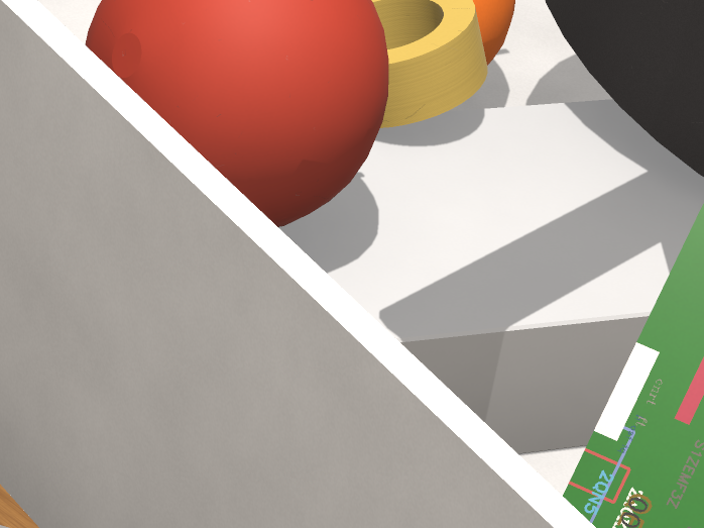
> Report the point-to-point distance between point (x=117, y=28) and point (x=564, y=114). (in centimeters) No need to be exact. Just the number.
17
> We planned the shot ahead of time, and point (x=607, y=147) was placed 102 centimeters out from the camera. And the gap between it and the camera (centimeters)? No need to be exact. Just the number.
102
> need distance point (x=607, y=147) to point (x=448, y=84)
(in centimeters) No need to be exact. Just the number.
5
